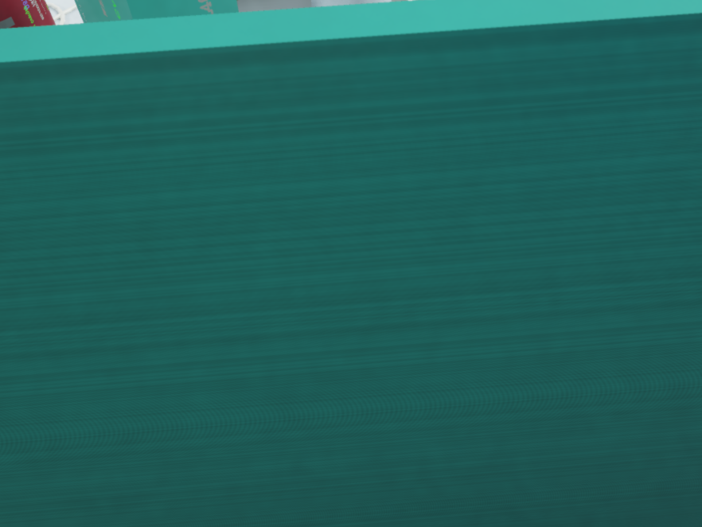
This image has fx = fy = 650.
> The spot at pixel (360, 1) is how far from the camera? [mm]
594 mm
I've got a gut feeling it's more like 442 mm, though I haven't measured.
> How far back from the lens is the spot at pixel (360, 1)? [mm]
594 mm
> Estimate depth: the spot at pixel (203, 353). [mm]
381 mm
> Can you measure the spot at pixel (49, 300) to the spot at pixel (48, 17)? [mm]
299 mm
